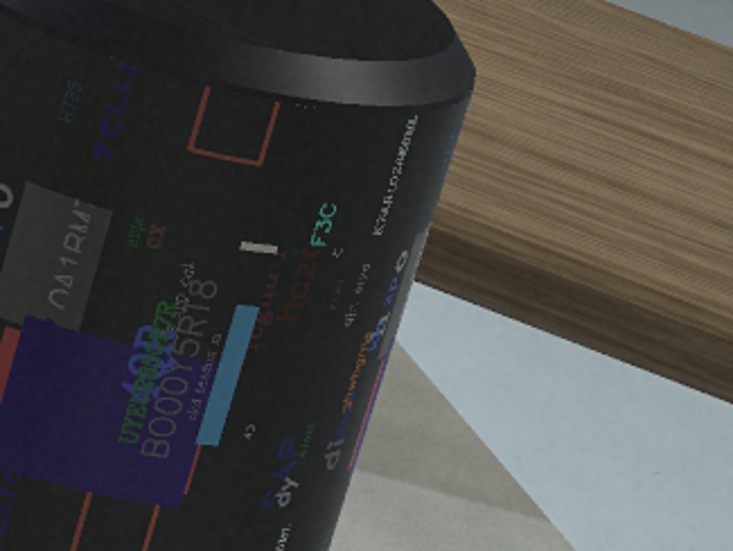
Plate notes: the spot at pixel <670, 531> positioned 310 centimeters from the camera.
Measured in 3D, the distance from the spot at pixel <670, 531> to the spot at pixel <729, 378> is 135.8 centimeters.
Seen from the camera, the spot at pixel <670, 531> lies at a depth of 310 centimeters.
